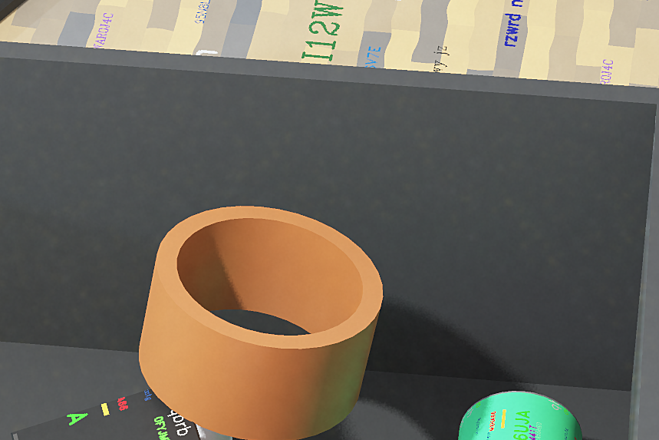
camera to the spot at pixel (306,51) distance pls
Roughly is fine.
1.7 m.

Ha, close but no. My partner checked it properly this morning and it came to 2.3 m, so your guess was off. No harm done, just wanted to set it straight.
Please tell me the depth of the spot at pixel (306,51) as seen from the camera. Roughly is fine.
2.3 m.

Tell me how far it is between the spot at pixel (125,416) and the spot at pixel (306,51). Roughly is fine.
0.5 m.

